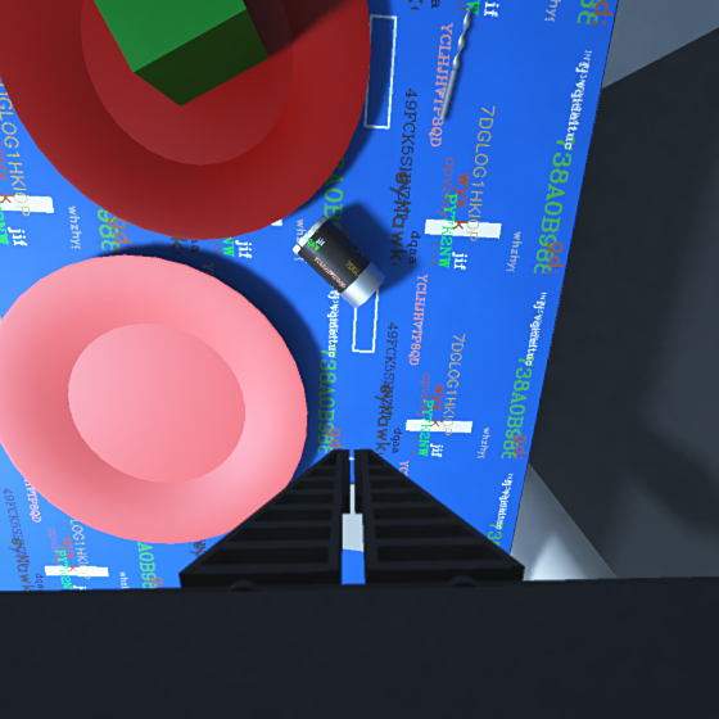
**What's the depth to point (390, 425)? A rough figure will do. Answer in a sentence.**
The range from the camera to point (390, 425) is 37 cm.

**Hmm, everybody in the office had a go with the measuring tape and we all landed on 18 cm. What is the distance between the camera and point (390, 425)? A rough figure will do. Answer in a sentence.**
The depth of point (390, 425) is 18 cm.

